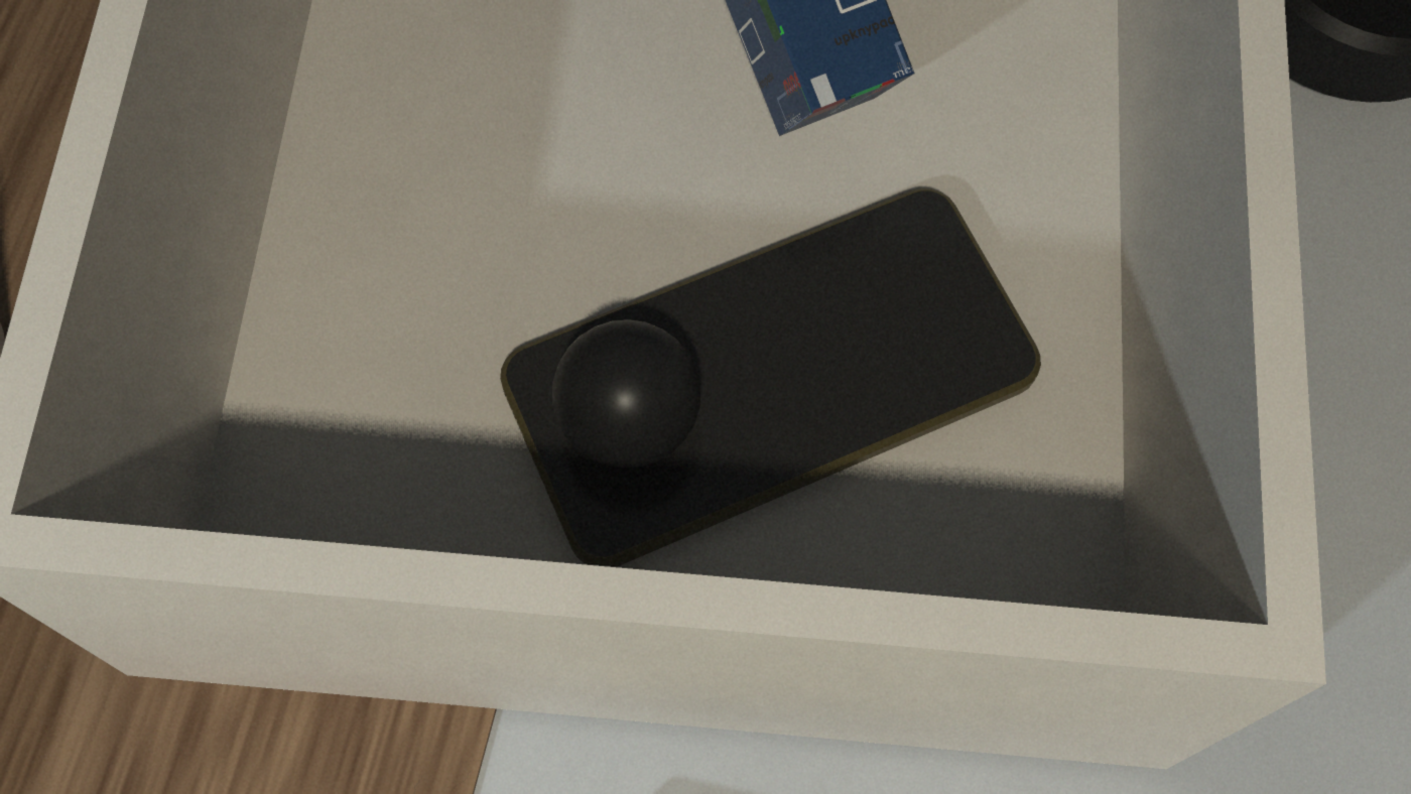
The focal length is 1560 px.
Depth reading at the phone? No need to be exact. It's roughly 0.48 m from the lens.
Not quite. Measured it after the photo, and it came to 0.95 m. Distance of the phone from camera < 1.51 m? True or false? True
